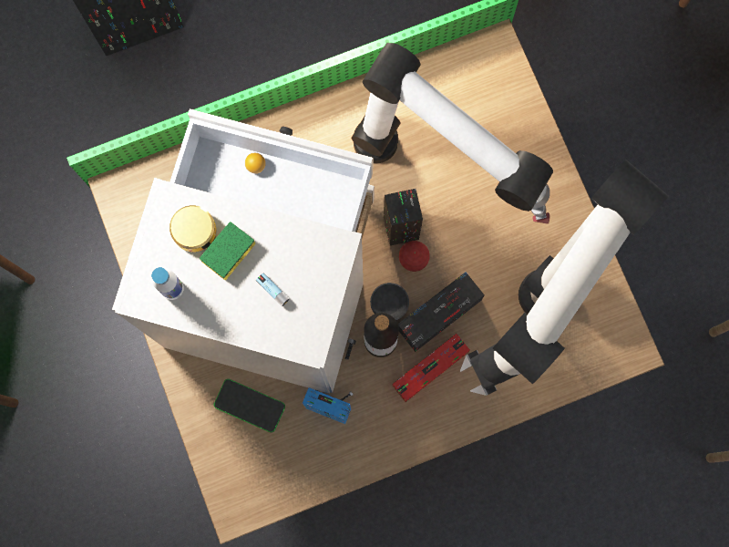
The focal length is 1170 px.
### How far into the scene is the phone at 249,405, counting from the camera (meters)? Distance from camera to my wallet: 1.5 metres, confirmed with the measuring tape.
2.68 metres.

